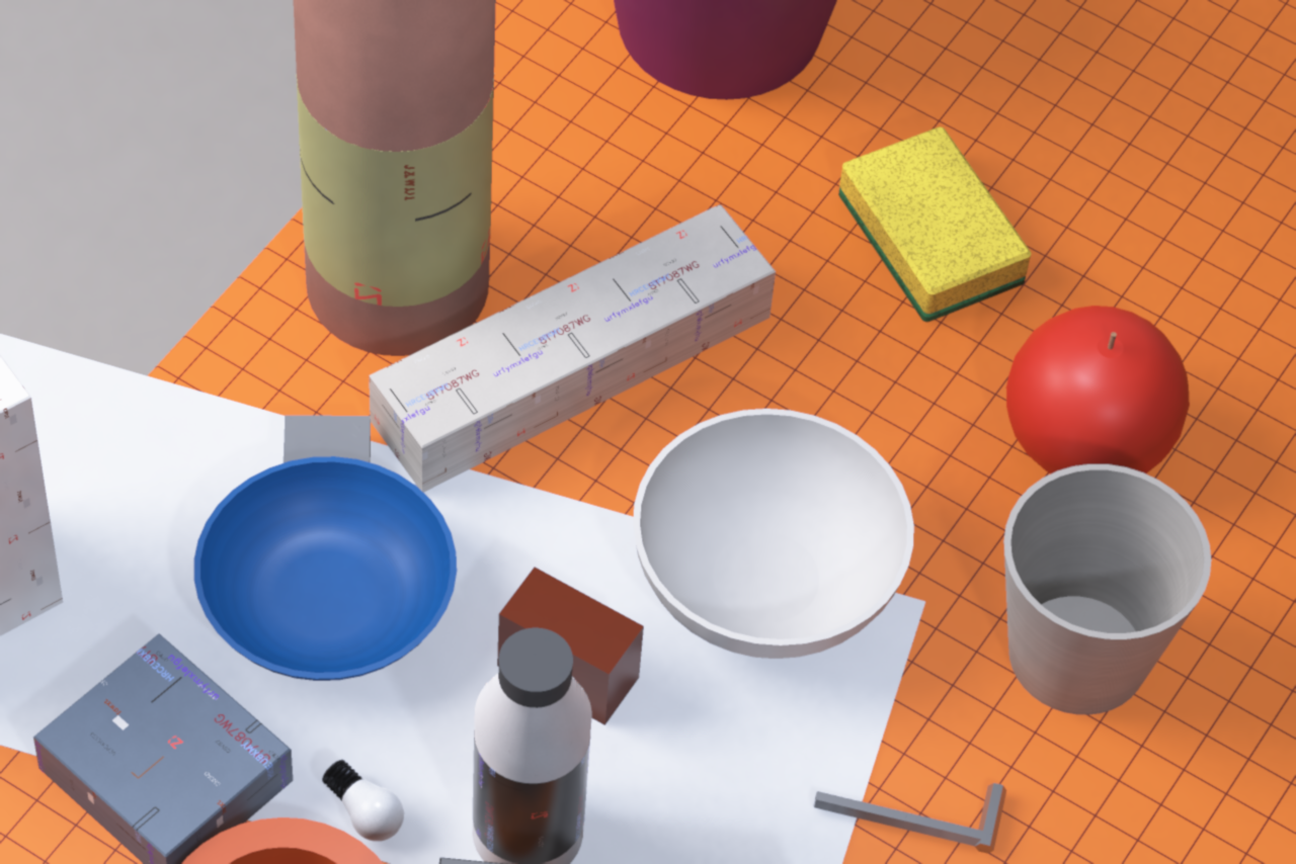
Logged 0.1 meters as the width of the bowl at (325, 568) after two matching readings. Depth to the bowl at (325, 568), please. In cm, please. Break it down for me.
Actual size = 10.0 cm, as given
Edges: (193, 568), (456, 568)
Size in the image = 456 - 193 = 263 px
Focal length ≈ 3690 px
Distance from the camera = focal length × actual size / size in the image = 3690 × 10.0 / 263 = 140.3 cm
